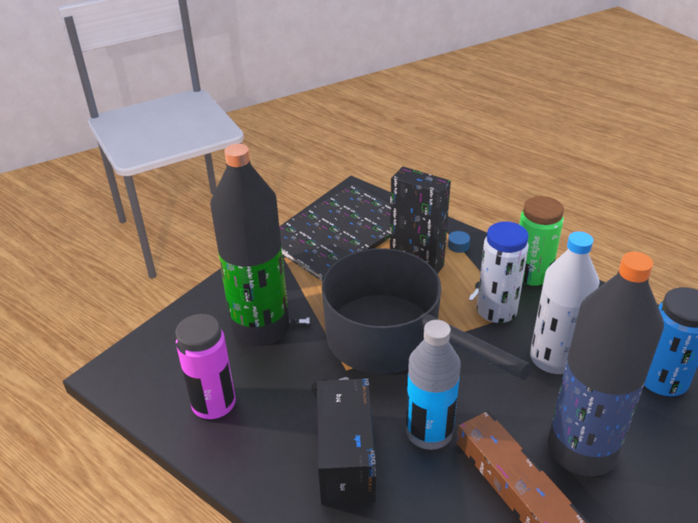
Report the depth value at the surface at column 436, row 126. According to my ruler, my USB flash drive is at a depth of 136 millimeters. Looks like 3436 millimeters.
